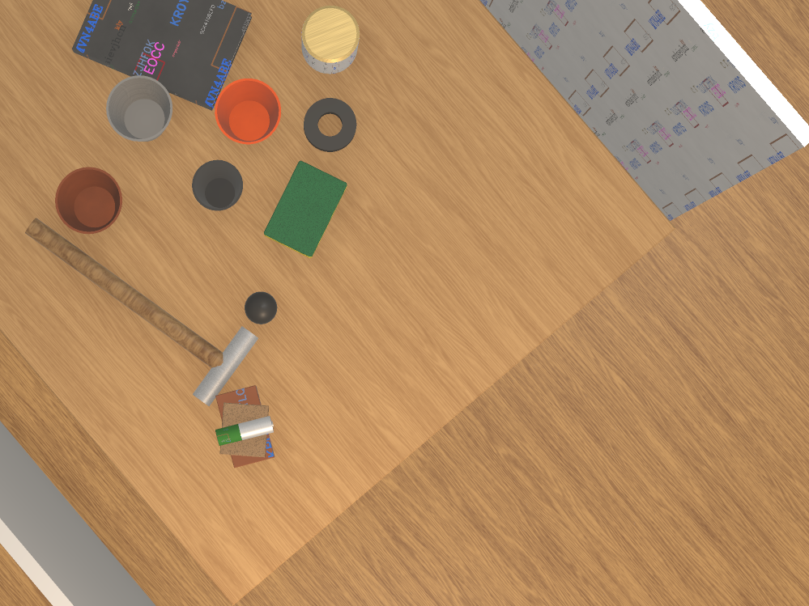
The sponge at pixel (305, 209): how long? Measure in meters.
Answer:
0.11 m end to end.
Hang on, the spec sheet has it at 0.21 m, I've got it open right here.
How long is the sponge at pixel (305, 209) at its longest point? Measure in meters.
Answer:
No need to estimate: it's 0.21 m.
